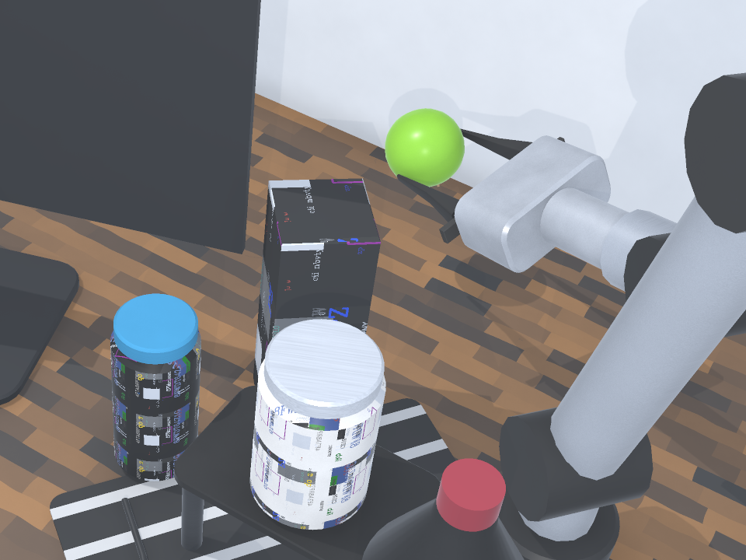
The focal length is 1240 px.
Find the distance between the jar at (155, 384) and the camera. Approx. 0.851 m
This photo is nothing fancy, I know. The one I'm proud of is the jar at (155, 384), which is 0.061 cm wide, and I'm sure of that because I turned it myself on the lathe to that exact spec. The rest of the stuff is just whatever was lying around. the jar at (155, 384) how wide It looks closer to 0.061 m, so I'd double-check that 0.061 cm.
